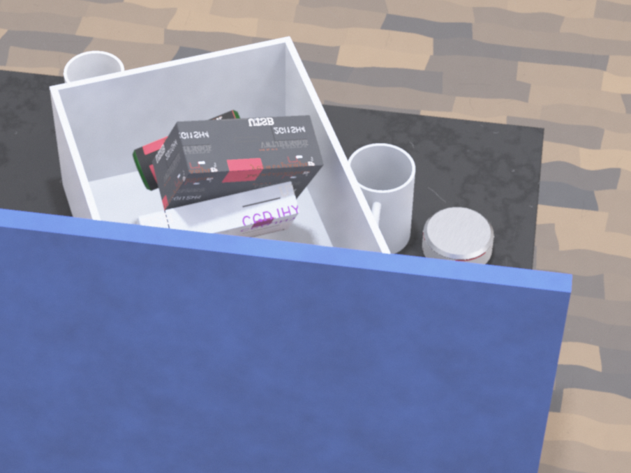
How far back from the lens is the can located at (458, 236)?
approximately 2.18 m
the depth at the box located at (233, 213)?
approximately 2.06 m
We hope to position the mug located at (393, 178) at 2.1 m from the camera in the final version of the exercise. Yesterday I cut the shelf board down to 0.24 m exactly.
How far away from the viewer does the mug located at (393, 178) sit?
approximately 2.21 m
